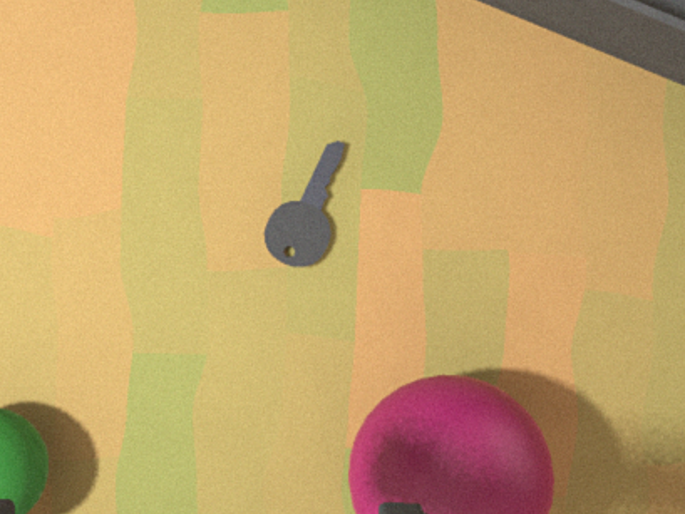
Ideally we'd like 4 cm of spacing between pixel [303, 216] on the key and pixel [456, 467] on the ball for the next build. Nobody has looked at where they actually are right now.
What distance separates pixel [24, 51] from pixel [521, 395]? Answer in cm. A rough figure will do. 22
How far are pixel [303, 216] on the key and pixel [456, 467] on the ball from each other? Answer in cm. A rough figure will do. 11
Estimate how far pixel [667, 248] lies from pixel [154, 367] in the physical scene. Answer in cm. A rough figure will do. 19
